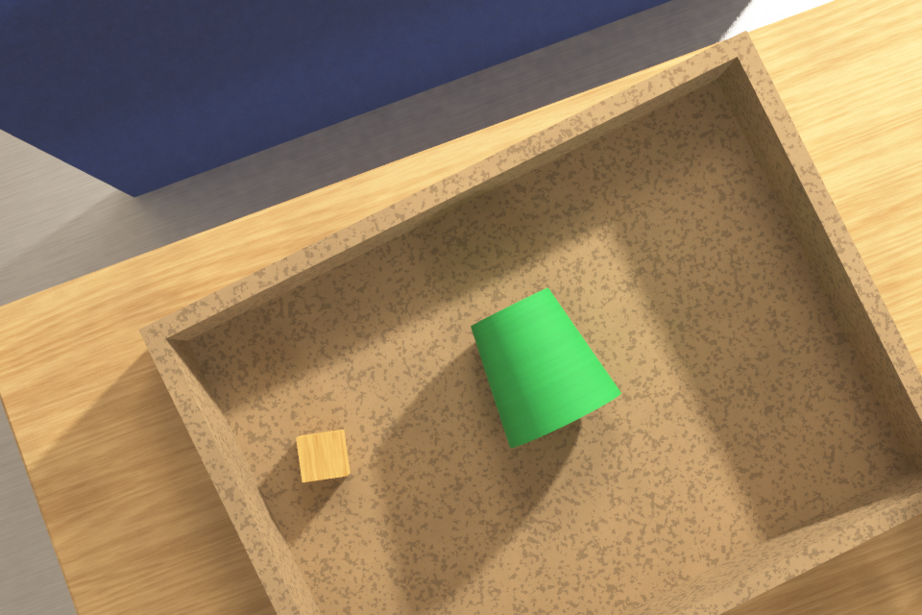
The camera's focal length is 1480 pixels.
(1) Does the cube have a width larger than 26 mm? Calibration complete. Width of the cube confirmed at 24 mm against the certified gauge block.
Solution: no
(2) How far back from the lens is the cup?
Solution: 693 mm
